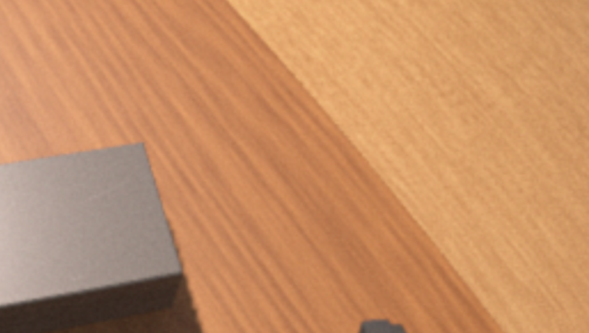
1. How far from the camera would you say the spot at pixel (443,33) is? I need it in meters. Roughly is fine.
1.61 m
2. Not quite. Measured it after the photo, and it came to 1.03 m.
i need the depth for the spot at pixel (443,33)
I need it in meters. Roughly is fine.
1.03 m
